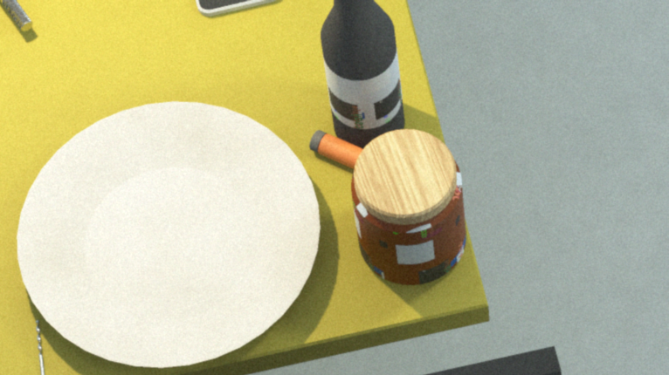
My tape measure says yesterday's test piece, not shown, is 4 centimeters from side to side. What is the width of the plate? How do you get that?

Depth: about 268.7 cm
Edges: (17, 234), (319, 234)
Apparent size = 319 - 17 = 302 px
Focal length: about 3270 px
True size = depth * apparent size / focal length = 268.7 * 302 / 3270 = 24.8 cm
